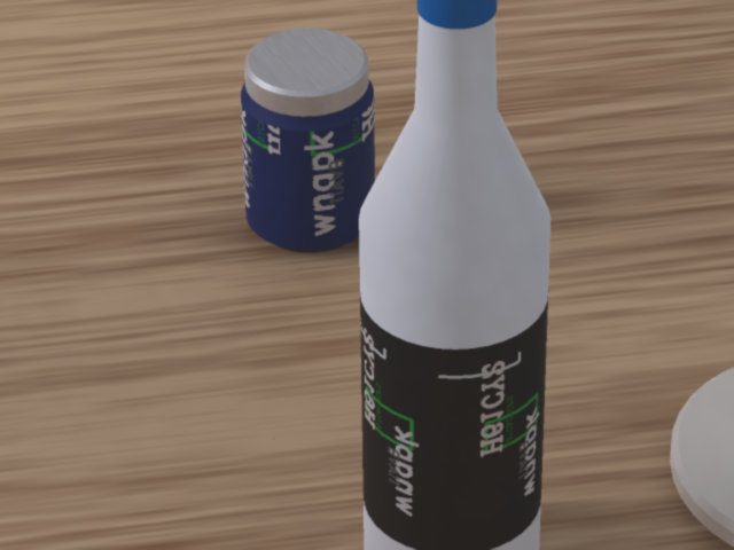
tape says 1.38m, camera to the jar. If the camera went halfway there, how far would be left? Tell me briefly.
That comes to 0.69m.
